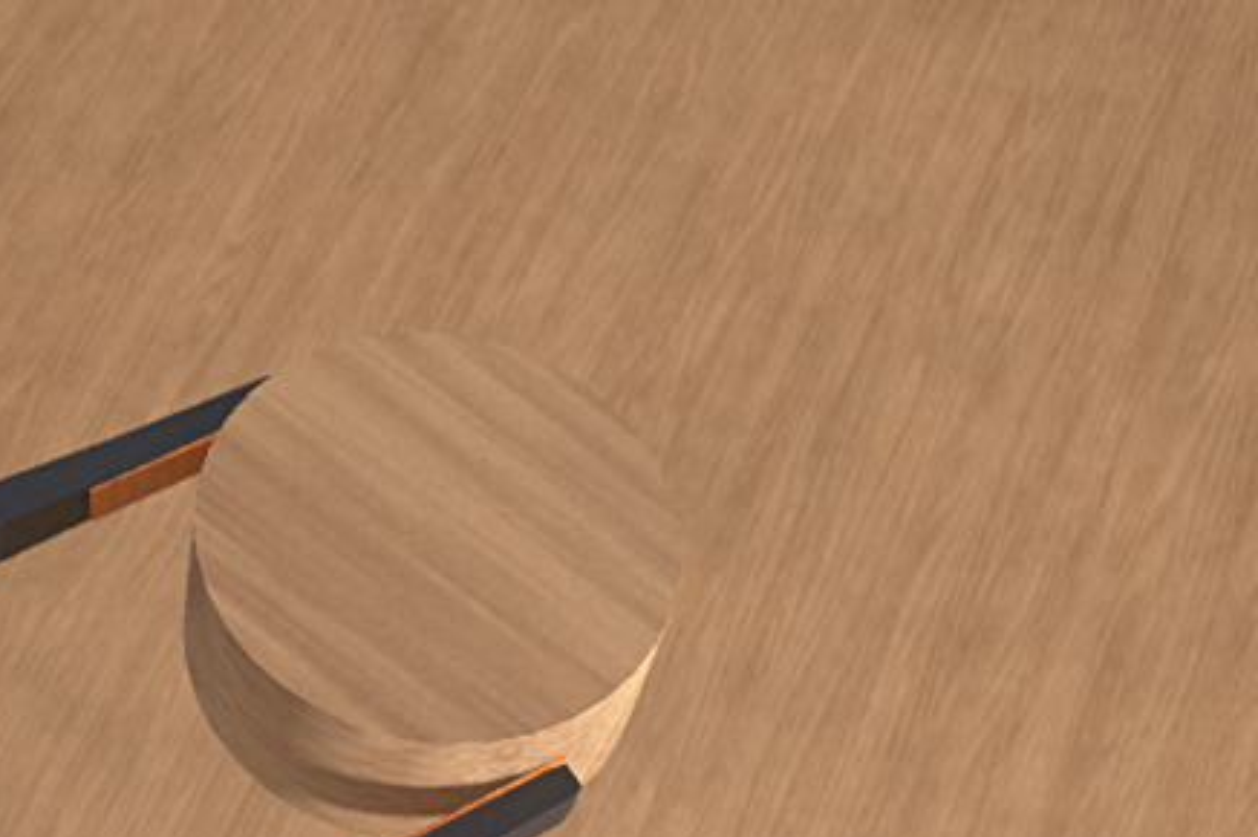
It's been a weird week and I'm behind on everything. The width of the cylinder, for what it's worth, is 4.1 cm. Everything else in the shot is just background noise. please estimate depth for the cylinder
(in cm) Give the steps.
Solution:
Physical size = 4.1 cm, as given
Edges: (191, 561), (667, 614)
Size in the image = √((667 - 191)² + (614 - 561)²) = 479 px
Focal length ≈ 2650 px
Depth = focal length · physical size / size in the image = 2650 · 4.1 / 479 = 22.7 cm
